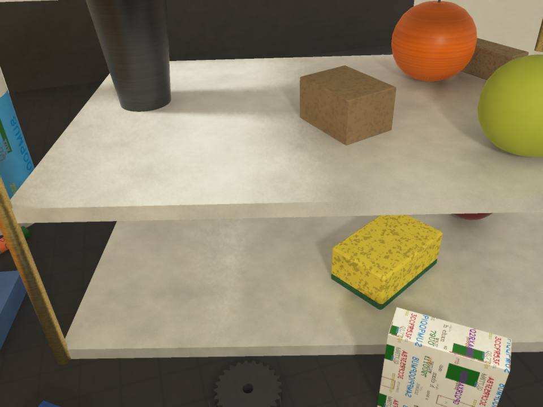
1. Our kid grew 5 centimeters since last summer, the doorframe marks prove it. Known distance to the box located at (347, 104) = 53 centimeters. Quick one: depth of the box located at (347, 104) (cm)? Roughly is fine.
53 centimeters
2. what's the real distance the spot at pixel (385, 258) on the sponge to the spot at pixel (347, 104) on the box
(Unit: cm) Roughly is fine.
~20 centimeters
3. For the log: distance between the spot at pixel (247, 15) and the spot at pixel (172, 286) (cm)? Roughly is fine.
~97 centimeters
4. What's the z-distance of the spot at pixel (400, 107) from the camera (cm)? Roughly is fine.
~64 centimeters
